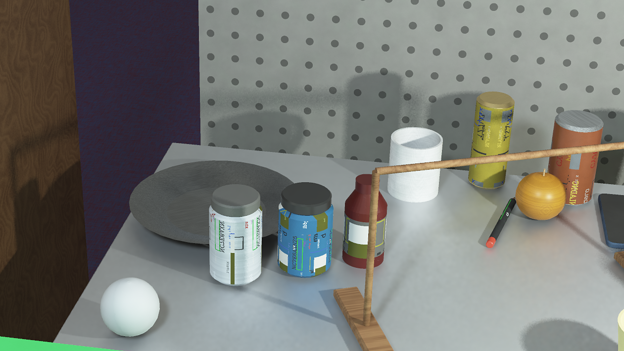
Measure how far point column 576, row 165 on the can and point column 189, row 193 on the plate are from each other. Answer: ~0.54m
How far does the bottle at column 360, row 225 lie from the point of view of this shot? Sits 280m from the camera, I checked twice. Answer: About 1.41m, going by the photo. Is 280m a typo?
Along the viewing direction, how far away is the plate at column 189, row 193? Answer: ~1.59m
